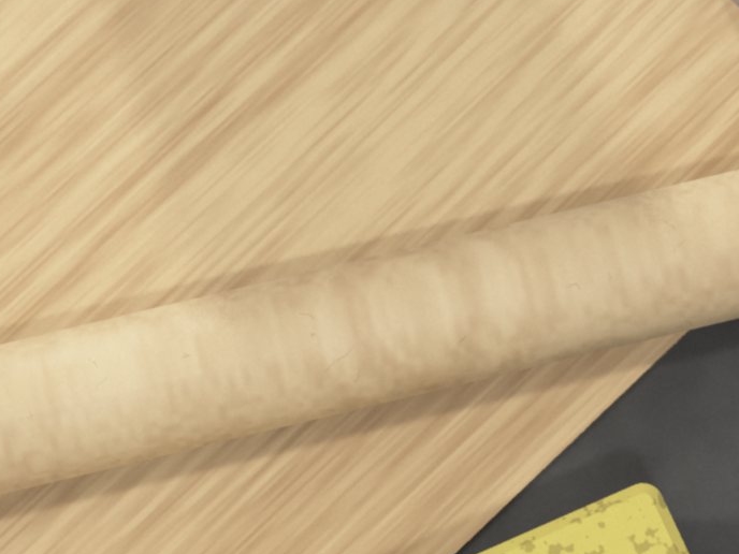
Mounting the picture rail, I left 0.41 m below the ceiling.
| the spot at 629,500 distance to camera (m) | 0.69 |
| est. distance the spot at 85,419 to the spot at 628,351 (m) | 0.1 |
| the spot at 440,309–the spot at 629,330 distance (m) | 0.03 |
